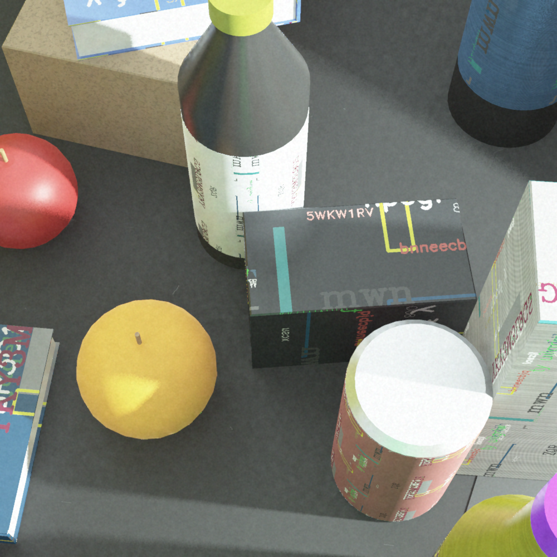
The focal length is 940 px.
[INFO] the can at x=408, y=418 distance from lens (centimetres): 41
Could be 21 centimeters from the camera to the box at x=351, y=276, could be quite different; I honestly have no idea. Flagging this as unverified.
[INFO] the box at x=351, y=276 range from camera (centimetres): 50
